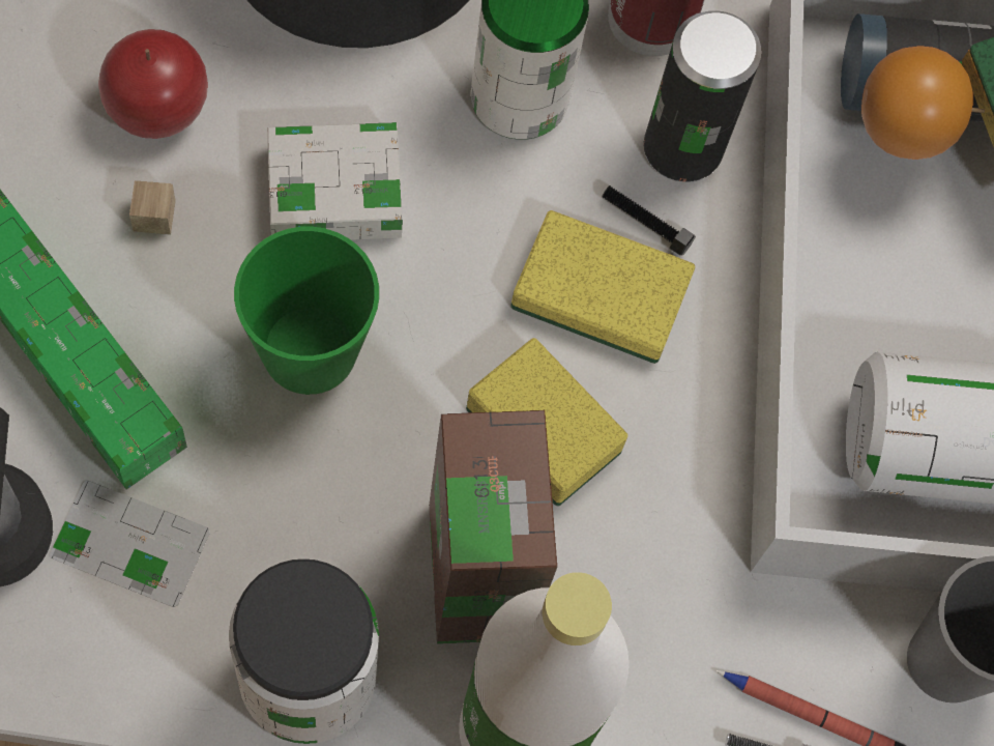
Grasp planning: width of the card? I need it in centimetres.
Approximately 5.2 cm.
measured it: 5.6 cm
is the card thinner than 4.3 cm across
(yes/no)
No.
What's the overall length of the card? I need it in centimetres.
It's 9.1 cm long.
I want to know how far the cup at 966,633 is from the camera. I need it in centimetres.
126.6 cm.
